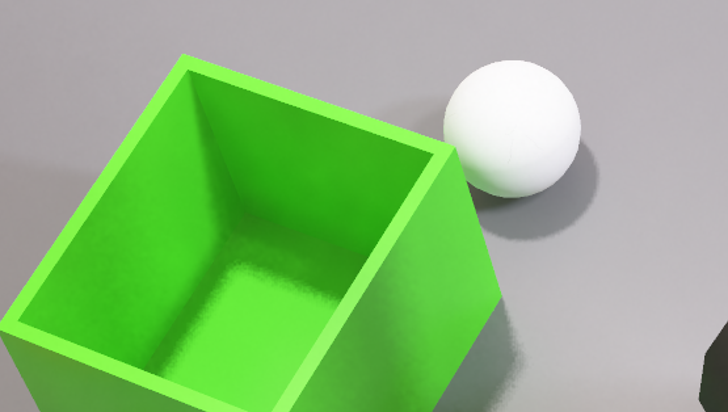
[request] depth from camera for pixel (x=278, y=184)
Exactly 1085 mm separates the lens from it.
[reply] 1085 mm
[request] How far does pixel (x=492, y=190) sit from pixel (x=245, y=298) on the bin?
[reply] 85 mm
